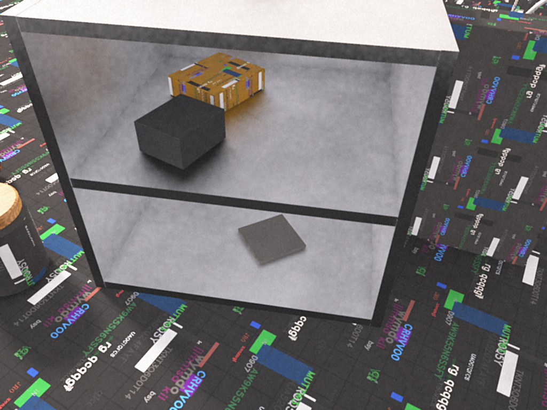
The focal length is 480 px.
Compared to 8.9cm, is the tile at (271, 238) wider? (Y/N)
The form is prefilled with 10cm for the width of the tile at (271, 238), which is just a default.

N

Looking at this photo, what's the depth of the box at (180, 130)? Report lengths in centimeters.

43.9

